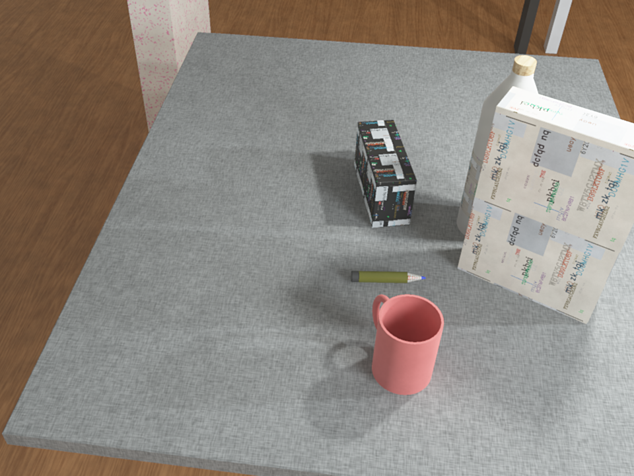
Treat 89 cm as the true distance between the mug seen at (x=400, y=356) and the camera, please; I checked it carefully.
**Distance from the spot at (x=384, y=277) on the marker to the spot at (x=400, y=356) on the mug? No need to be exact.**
21 cm

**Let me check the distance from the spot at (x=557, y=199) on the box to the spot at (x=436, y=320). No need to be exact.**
23 cm

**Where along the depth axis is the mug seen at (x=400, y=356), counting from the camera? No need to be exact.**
89 cm

